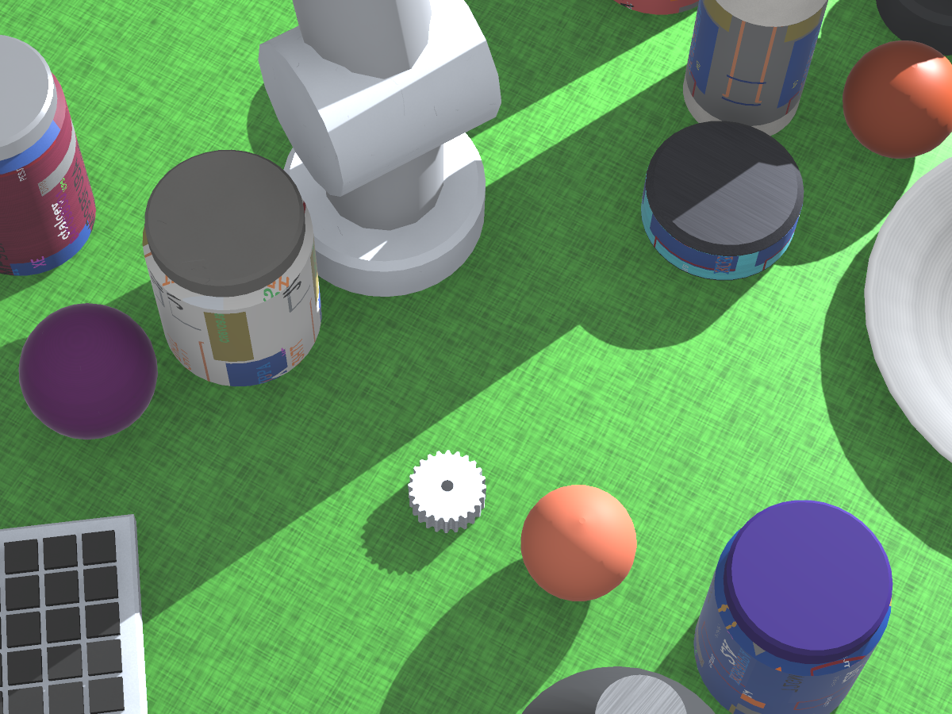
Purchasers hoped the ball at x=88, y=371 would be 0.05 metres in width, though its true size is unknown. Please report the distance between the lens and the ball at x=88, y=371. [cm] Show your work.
Real size: about 6.8 cm
Opposite edges: (19, 371), (157, 371)
Size in the image = 157 - 19 = 138 px
Focal length: about 1990 px
Depth = focal length * real size / size in the image = 1990 * 6.8 / 138 = 98.1 cm
